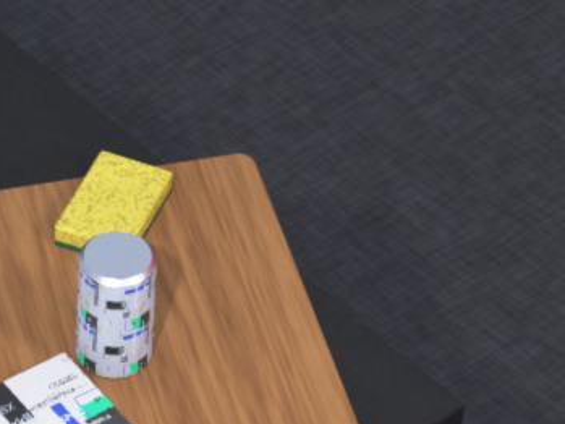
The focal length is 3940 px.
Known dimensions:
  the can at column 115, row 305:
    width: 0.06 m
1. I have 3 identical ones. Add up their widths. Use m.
That would be 0.18 m.
